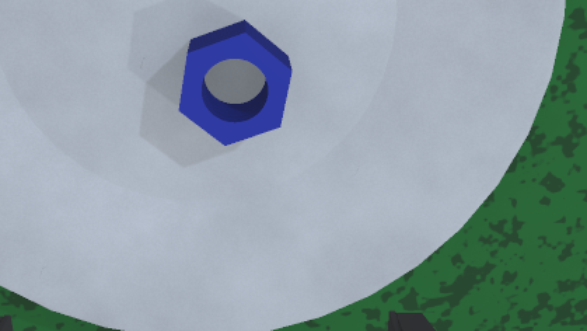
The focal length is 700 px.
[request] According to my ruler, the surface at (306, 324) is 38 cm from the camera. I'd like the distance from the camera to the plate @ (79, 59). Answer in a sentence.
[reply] The camera sees the plate @ (79, 59) at a depth of 30.6 cm.
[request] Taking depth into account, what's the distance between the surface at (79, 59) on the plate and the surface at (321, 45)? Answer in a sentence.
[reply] Measured point to point, the surface at (79, 59) on the plate and the surface at (321, 45) are 10.8 cm apart.
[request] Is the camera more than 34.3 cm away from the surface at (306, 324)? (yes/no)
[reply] yes
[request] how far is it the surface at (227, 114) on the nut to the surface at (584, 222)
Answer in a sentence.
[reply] The Euclidean distance from the surface at (227, 114) on the nut to the surface at (584, 222) measures 19.3 cm.
